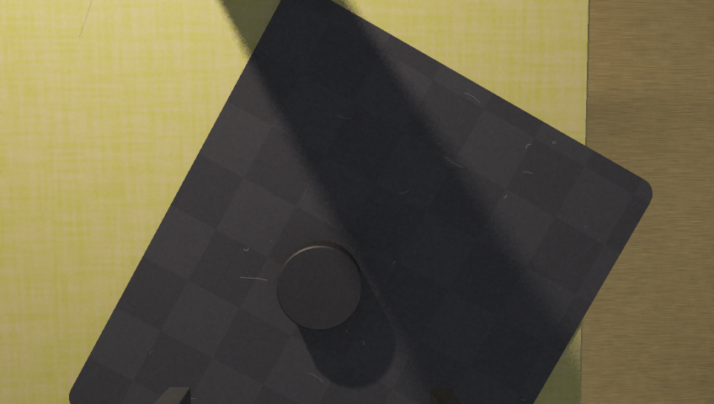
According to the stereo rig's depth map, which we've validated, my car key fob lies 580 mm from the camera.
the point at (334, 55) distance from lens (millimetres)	402
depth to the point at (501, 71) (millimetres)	407
